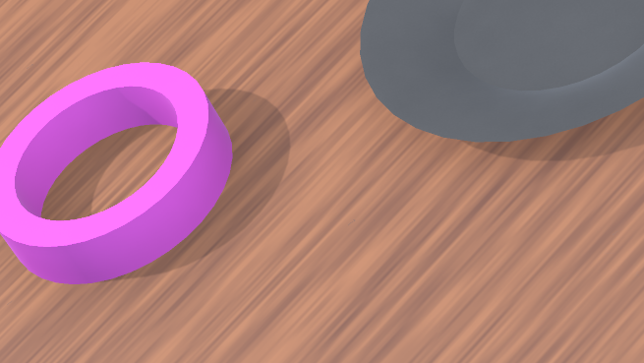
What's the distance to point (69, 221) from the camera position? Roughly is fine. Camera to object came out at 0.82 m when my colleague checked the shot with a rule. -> 0.82 m
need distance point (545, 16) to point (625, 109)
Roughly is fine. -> 0.05 m
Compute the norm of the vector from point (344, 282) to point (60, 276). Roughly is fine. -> 0.1 m
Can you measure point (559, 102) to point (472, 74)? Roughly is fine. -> 0.04 m
